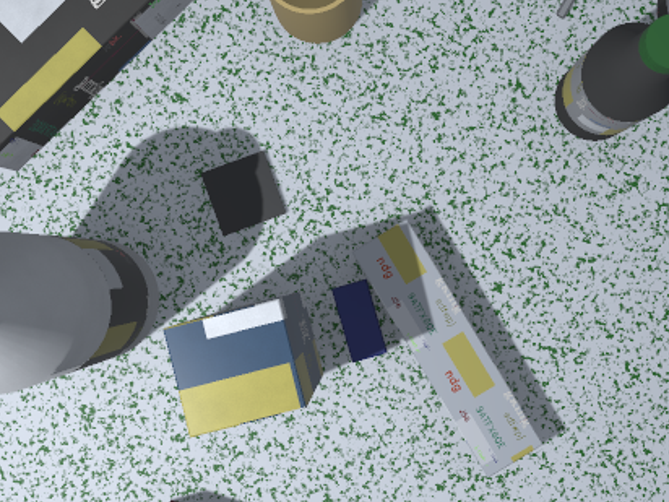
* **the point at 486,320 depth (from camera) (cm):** 85.8
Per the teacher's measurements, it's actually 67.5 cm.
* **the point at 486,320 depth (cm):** 67.5
